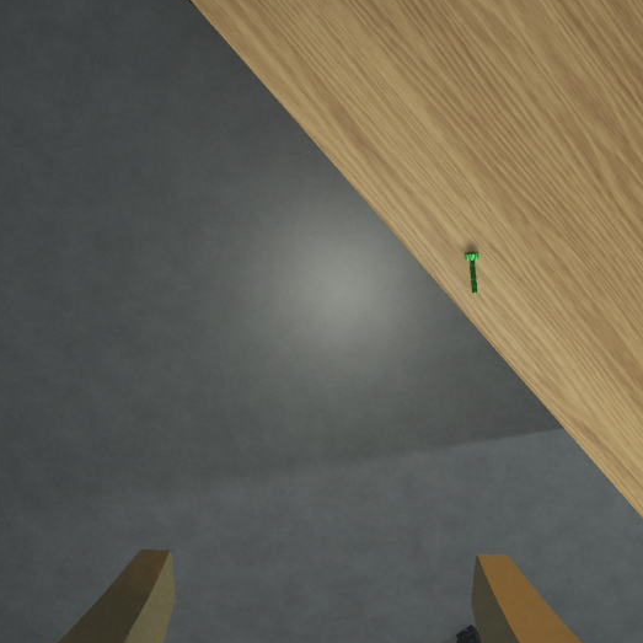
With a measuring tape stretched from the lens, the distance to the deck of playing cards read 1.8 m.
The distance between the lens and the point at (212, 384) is 1.207 m.
